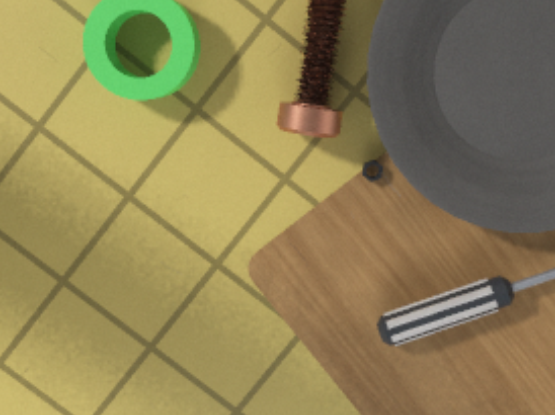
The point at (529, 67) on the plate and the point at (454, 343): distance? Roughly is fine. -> 15 centimetres.
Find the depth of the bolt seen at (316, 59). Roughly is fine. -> 38 centimetres.
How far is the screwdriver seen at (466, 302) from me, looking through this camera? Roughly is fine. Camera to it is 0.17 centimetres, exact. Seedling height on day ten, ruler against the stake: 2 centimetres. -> 0.17 centimetres can't be right. It looks like about 40 centimetres.
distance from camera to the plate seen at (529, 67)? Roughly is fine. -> 40 centimetres.
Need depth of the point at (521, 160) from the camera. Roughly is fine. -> 40 centimetres.
